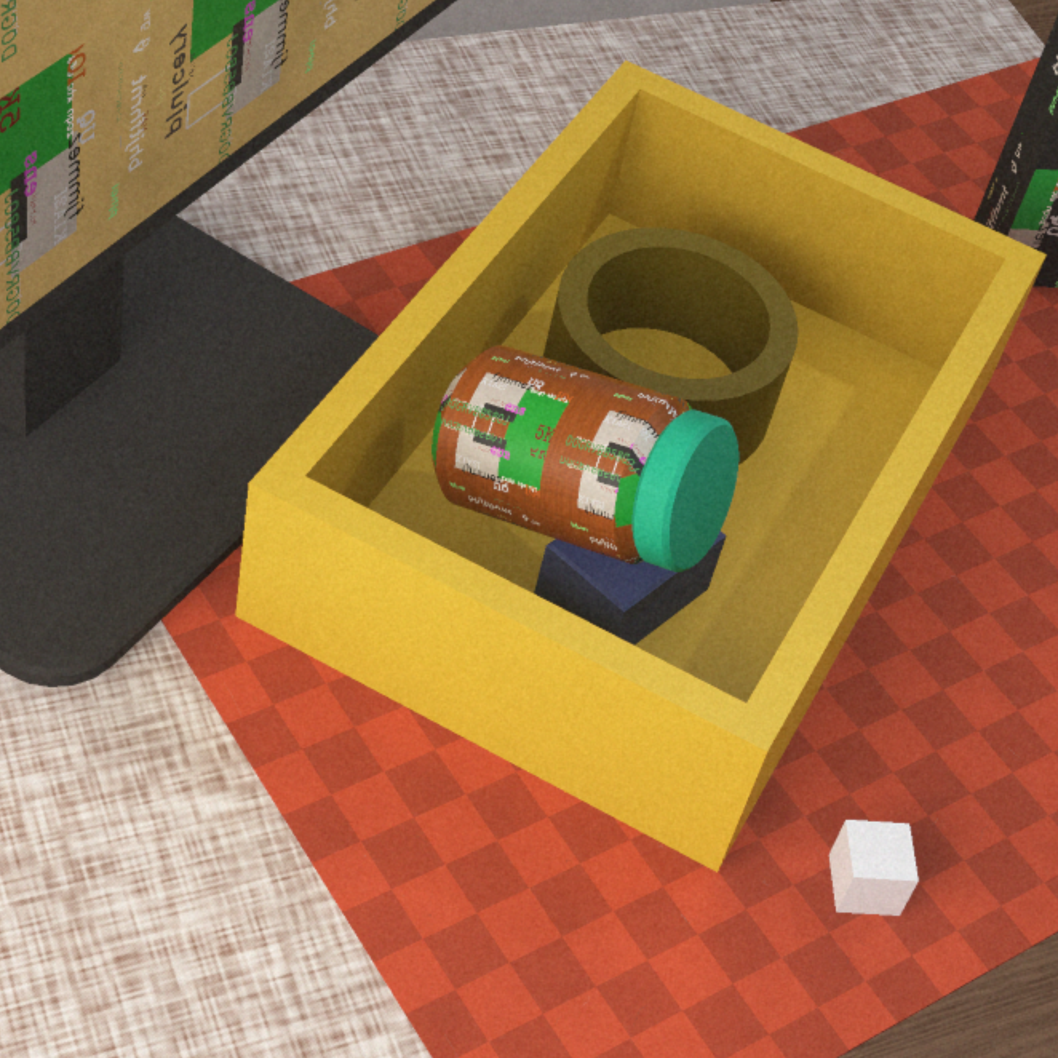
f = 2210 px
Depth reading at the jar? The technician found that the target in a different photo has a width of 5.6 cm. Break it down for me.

Actual span ~ 6.1 cm
Endpoints: (557, 537), (611, 377)
Span in pixels = sqrt((611 - 557)**2 + (537 - 377)**2) = 169 px
Depth = focal length * actual span / span in pixels = 2210 * 6.1 / 169 = 79.8 cm
